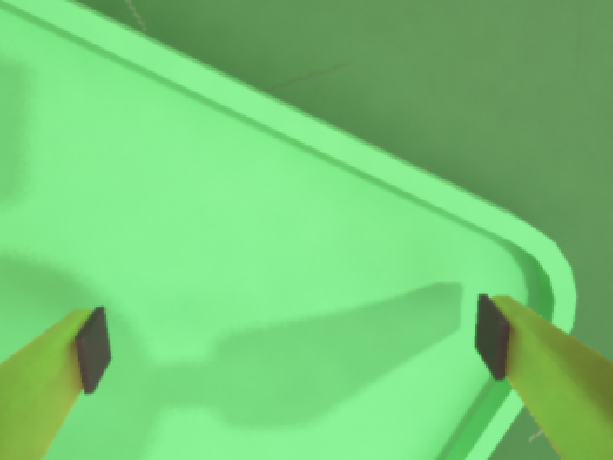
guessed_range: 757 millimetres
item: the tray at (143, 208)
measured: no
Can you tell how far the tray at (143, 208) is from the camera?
about 139 millimetres
